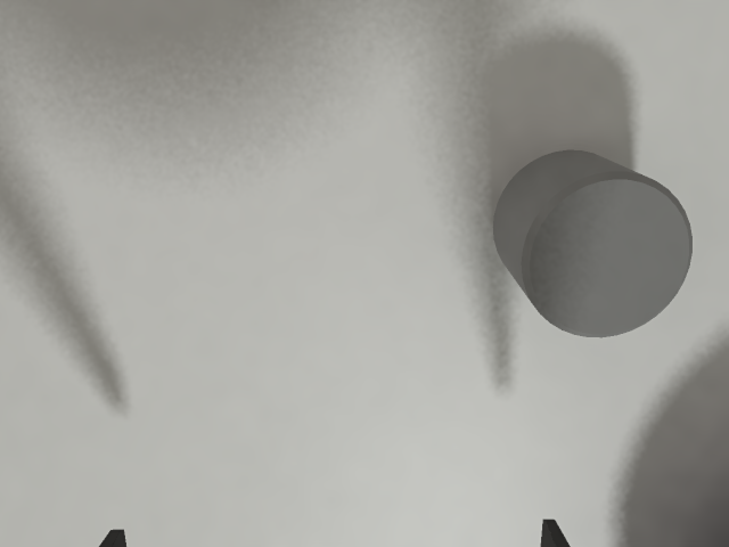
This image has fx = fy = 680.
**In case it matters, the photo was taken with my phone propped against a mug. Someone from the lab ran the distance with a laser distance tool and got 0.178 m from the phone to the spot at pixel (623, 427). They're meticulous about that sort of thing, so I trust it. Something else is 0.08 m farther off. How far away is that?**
0.258 m.

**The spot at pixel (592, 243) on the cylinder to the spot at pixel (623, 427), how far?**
0.072 m.

